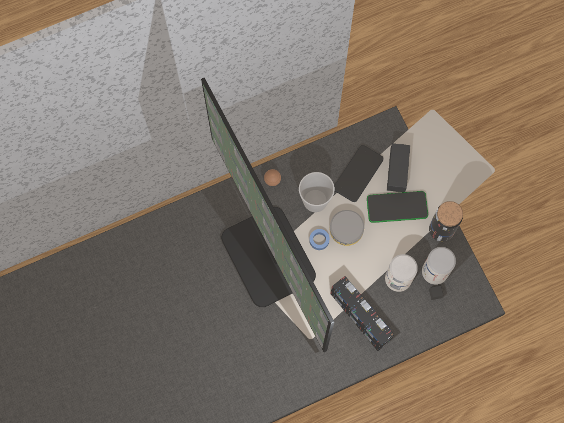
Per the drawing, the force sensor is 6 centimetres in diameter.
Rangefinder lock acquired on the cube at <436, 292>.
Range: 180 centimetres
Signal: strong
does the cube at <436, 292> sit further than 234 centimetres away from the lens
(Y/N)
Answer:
N
